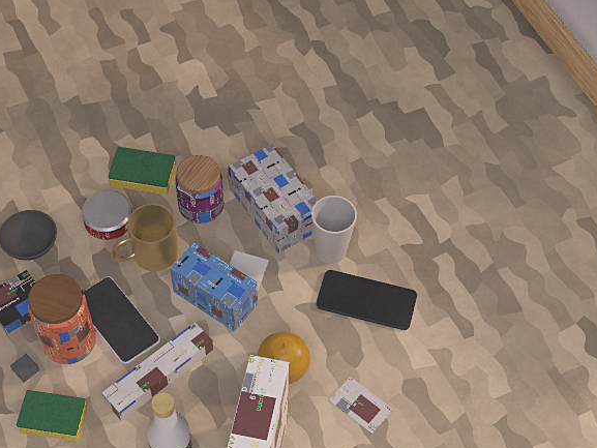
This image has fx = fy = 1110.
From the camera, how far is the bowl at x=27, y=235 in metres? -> About 1.89 m
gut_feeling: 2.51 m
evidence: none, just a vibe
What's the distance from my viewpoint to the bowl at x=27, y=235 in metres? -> About 1.89 m
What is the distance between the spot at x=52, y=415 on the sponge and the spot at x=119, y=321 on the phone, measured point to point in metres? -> About 0.2 m
